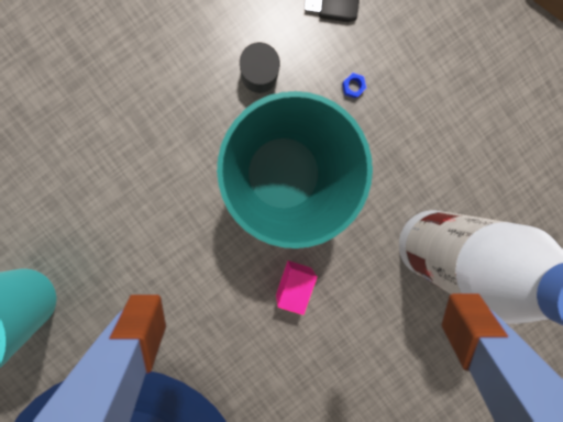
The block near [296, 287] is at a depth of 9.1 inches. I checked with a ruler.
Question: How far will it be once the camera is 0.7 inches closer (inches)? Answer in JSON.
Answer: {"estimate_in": 8.4}

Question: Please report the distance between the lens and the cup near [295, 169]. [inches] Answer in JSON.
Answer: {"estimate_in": 9.7}

